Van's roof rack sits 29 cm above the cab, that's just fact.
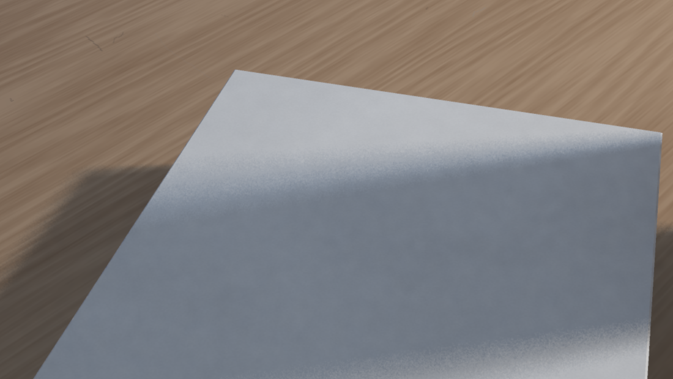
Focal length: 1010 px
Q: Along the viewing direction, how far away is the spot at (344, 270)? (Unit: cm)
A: 33.4
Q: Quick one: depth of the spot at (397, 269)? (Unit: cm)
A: 33.4
